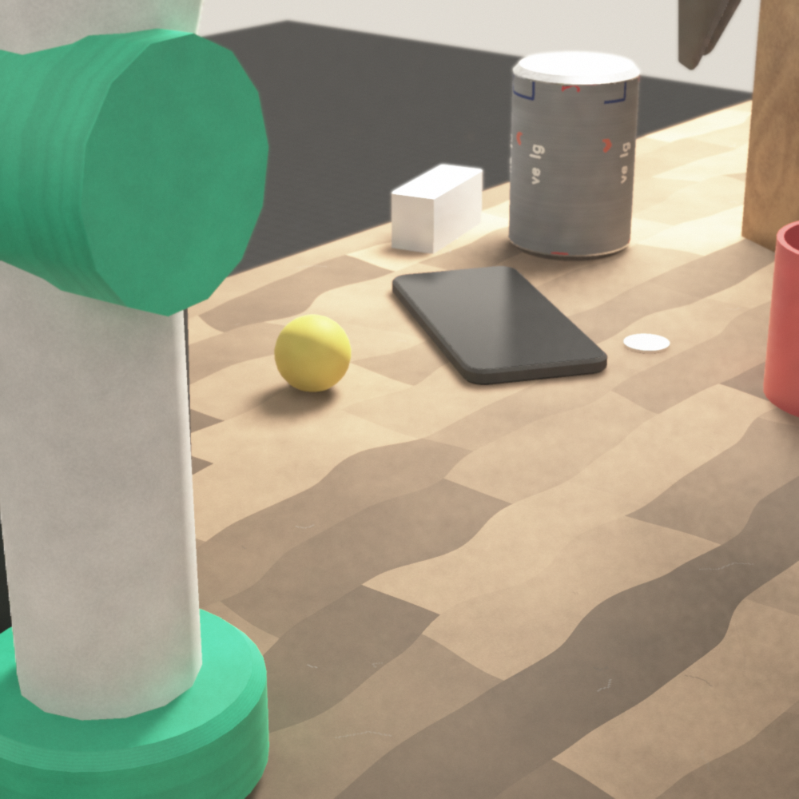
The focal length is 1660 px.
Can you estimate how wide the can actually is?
About 72 mm.

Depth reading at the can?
About 954 mm.

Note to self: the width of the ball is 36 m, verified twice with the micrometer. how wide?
About 36 mm, going by the photo. Is 36 m a typo?

